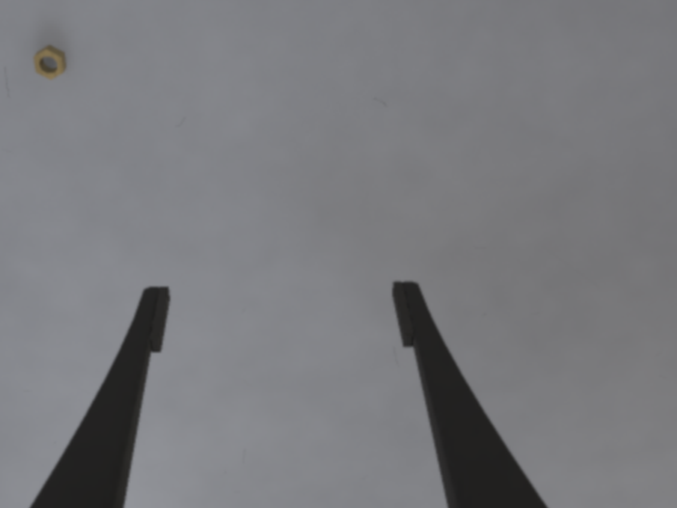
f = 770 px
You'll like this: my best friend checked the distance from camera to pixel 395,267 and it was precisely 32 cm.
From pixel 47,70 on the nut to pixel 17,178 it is 4.9 cm.
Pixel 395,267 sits 32 cm from the camera.
